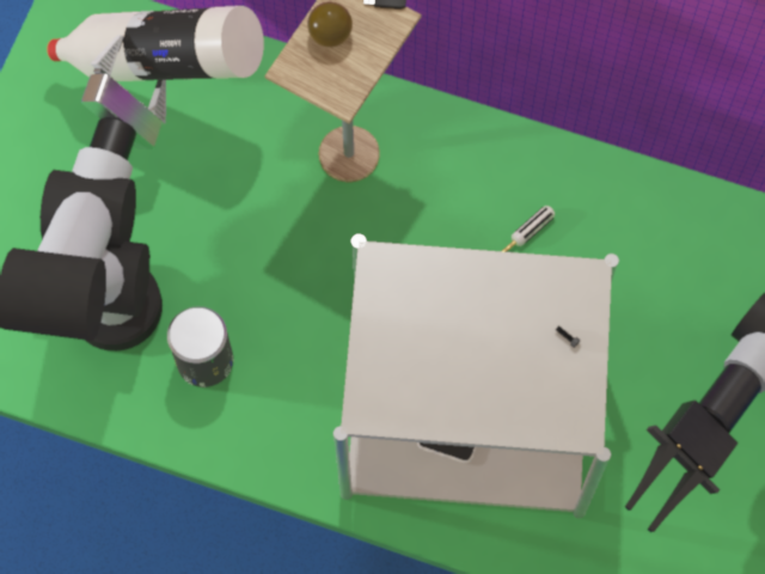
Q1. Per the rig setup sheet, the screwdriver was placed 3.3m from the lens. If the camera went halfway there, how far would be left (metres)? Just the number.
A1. 1.65

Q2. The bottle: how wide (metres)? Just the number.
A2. 0.12

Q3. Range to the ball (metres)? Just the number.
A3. 2.91

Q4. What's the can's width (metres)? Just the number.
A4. 0.1

